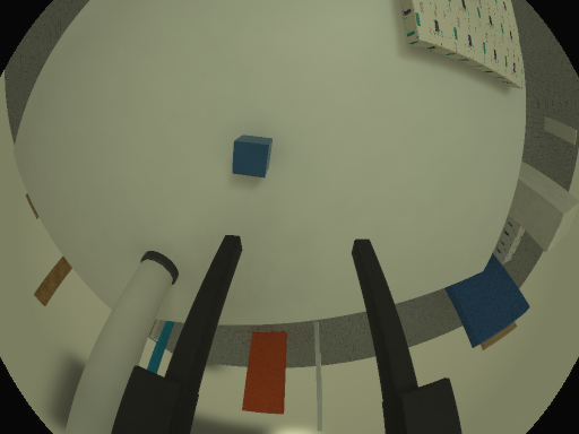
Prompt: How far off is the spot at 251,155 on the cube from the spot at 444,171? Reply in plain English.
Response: Between the spot at 251,155 on the cube and the spot at 444,171, the distance is 275 mm.

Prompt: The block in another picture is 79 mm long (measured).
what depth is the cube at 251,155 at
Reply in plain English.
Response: Seen from the camera, the cube at 251,155 lies at a depth of 199 mm.

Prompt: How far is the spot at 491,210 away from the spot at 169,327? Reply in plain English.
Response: Measured point to point, the spot at 491,210 and the spot at 169,327 are 3036 mm apart.

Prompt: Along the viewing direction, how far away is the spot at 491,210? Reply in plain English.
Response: In camera coordinates, the spot at 491,210 has a depth of 262 mm.

